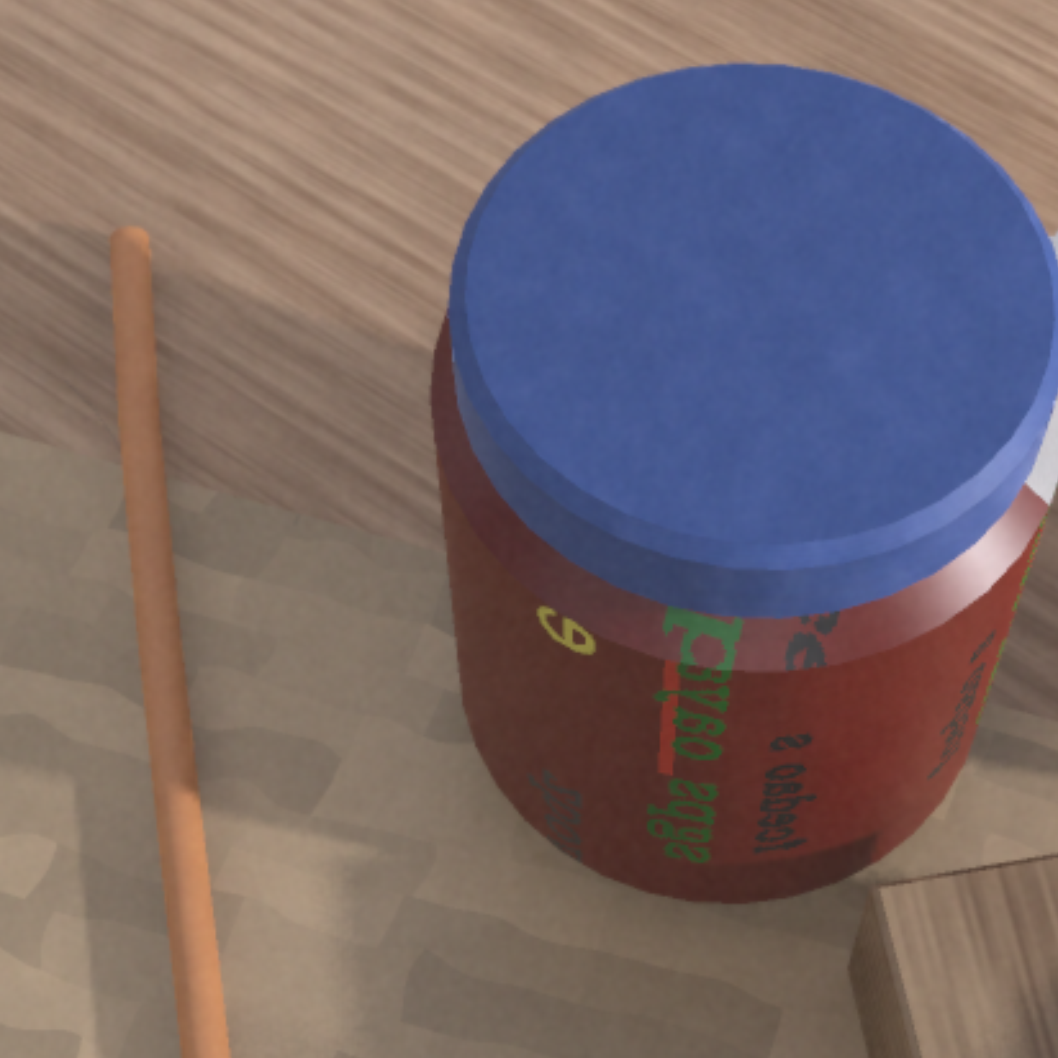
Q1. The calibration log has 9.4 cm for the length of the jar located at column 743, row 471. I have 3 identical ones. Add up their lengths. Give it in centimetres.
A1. 28.2 cm.

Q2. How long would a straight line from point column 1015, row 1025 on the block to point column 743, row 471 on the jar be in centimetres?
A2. 6.9 cm.

